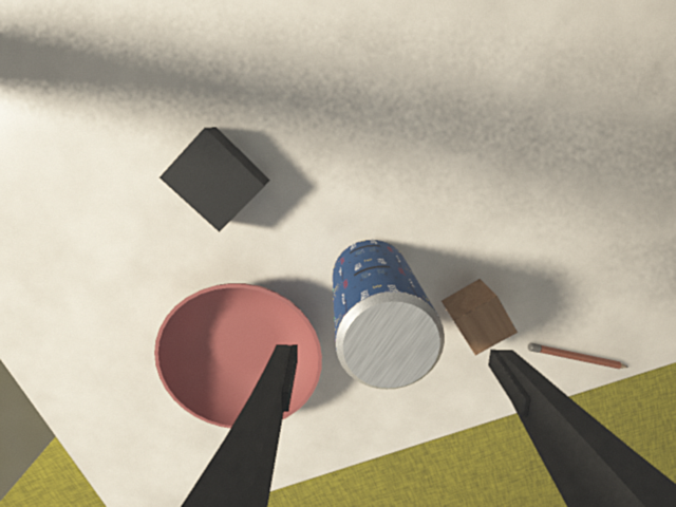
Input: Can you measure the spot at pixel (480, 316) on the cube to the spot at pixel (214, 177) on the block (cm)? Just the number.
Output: 23.2
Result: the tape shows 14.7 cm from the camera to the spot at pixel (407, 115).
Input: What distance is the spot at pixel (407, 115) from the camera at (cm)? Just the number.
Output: 14.7
